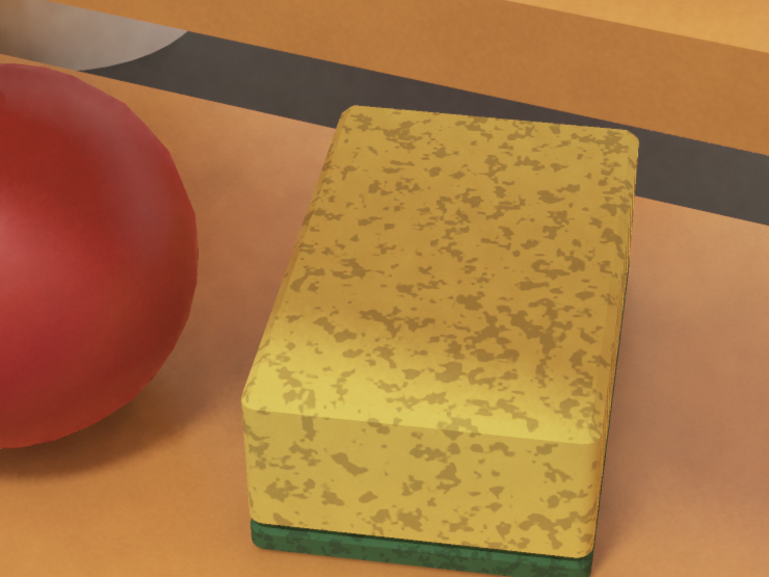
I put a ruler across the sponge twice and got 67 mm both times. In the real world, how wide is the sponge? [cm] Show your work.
True size ≈ 6.7 cm (from the question)
So the width is 6.7 cm.
